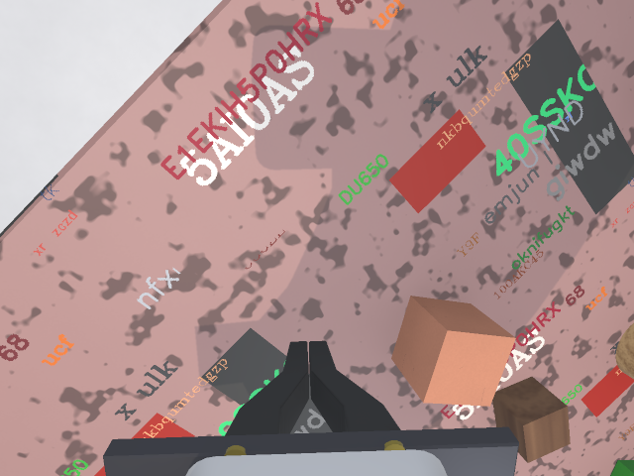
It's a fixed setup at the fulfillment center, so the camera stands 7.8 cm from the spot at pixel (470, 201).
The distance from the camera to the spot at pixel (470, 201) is 7.8 cm.
